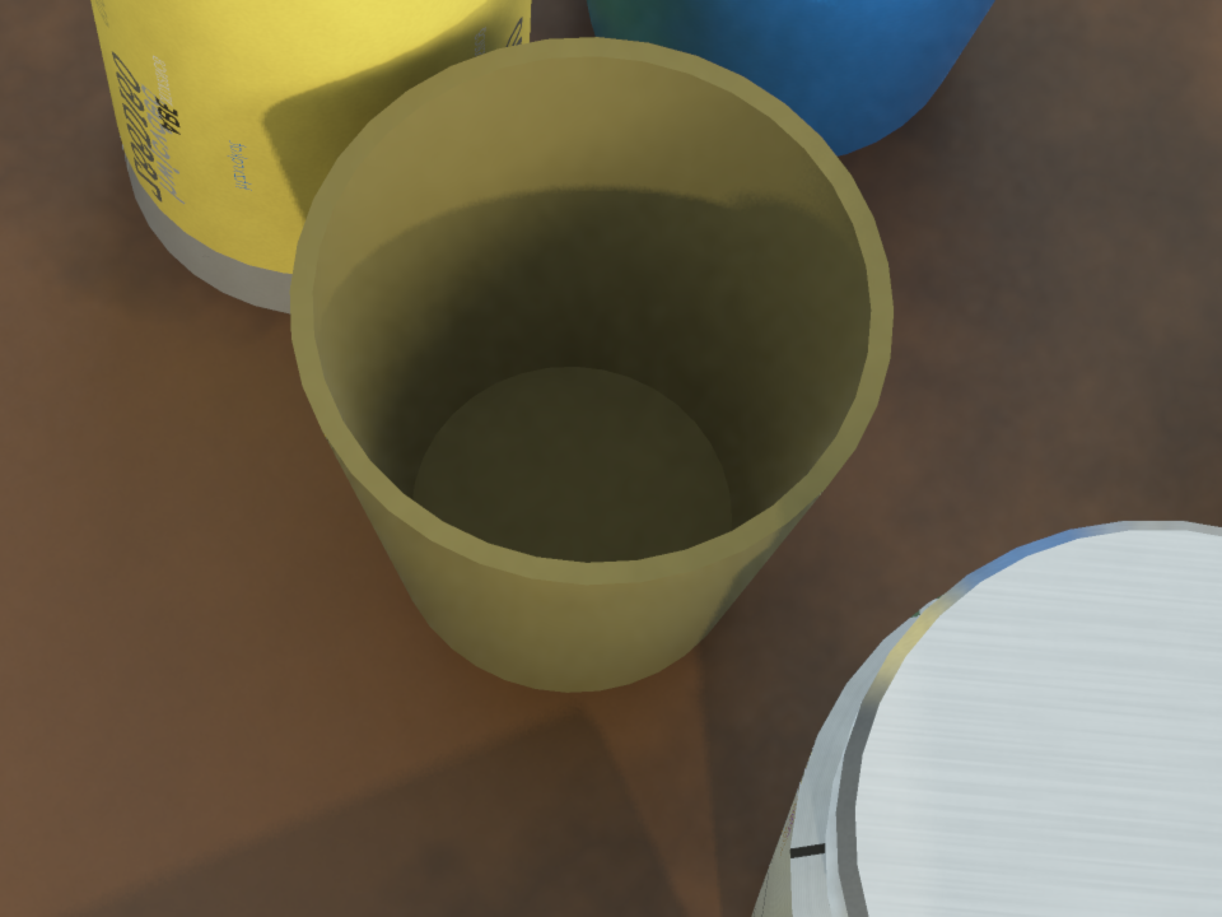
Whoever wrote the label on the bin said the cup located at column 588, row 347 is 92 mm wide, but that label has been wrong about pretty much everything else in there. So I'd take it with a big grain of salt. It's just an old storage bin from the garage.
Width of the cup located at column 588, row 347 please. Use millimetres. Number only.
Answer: 79
